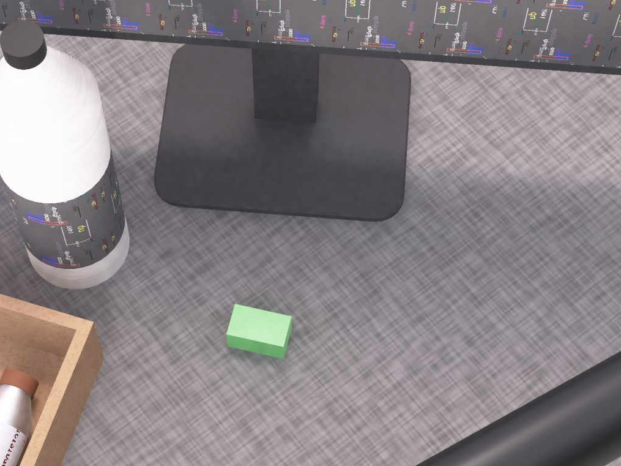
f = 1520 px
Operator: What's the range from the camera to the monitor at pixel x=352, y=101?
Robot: ~137 centimeters
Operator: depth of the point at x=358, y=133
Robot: ~136 centimeters
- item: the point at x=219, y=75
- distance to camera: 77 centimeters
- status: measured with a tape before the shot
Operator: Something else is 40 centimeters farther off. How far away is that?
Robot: 117 centimeters
